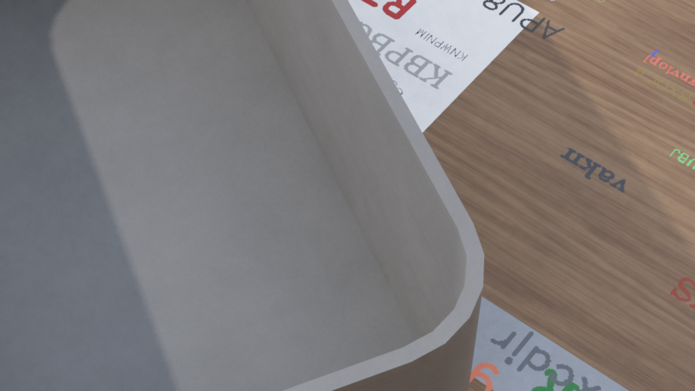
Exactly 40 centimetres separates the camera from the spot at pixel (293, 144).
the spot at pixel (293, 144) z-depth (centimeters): 40
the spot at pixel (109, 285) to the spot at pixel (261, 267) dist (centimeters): 4.2
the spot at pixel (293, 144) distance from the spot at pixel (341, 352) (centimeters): 7.2
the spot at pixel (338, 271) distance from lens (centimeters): 37.3
